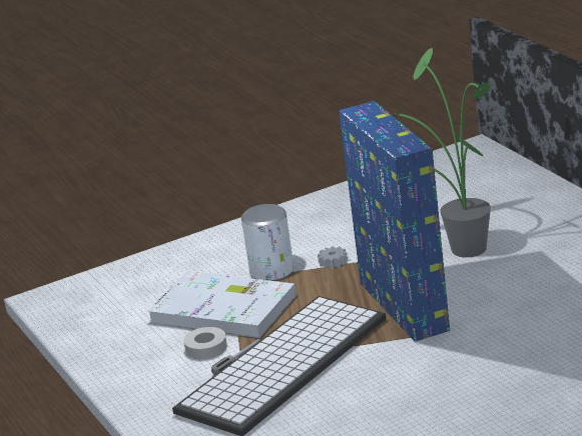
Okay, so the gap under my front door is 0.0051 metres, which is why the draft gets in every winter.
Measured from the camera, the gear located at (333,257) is 2.83 metres away.
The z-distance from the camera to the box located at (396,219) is 2.52 metres.
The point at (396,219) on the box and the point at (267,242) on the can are 0.33 metres apart.
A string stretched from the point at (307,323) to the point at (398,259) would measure 0.19 metres.
